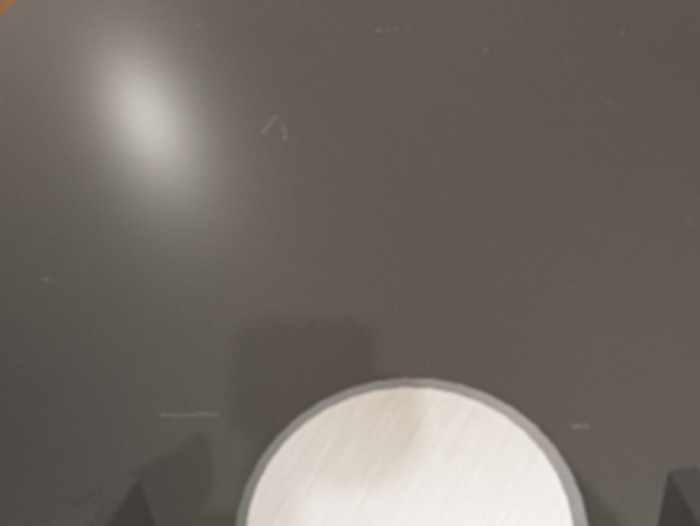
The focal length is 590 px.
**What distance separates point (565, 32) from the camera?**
0.37 m

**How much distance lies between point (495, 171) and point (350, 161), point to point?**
0.08 m

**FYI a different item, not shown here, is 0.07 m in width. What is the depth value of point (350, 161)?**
0.32 m

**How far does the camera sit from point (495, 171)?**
0.3 m

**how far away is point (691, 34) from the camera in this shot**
0.35 m

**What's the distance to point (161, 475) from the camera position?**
0.24 m

